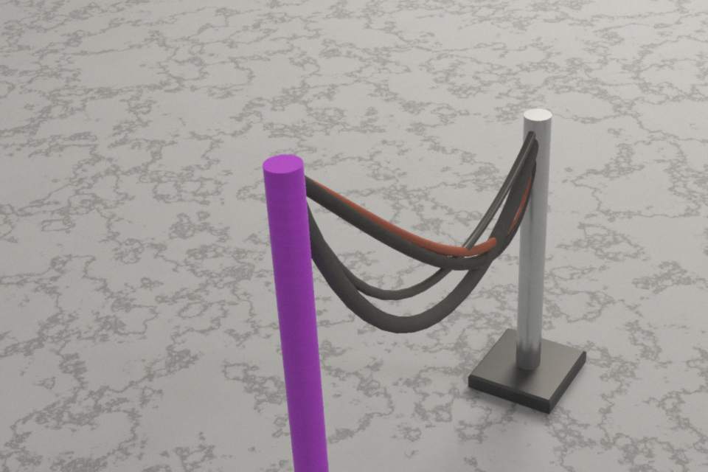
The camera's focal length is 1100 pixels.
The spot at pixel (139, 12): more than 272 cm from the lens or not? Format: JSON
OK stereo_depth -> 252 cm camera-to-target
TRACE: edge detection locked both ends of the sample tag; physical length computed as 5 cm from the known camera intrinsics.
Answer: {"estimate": false}
